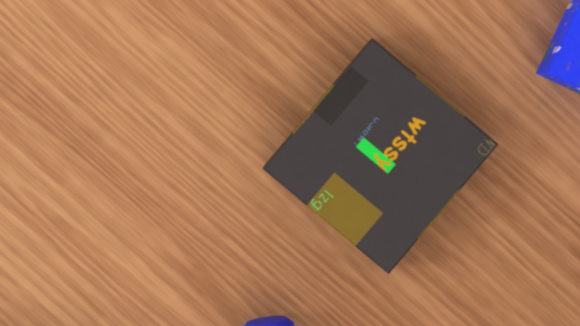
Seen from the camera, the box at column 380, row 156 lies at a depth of 55.9 centimetres.
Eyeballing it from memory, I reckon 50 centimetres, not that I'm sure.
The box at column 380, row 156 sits 55.9 centimetres from the camera.
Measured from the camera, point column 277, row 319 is 57.6 centimetres away.
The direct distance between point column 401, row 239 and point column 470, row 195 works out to 4.8 centimetres.
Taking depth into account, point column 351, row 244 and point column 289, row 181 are 5.1 centimetres apart.
